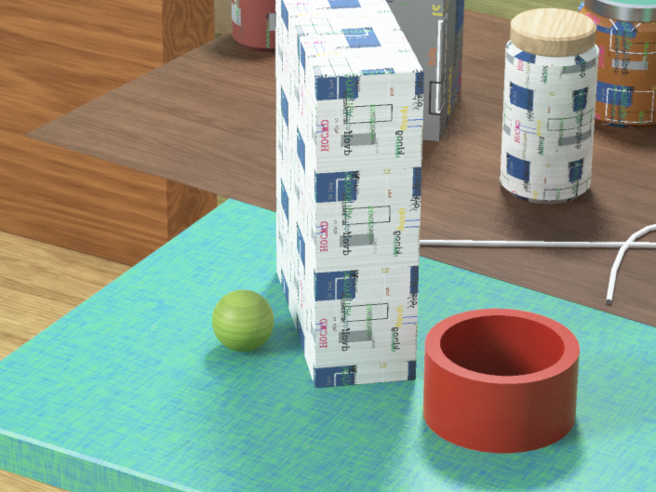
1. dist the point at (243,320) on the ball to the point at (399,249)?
0.4 feet
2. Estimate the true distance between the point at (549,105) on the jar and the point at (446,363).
1.1 feet
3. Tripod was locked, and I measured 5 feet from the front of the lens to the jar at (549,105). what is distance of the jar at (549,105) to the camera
5 feet
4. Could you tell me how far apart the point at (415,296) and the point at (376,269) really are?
0.1 feet
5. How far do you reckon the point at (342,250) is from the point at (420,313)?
0.4 feet
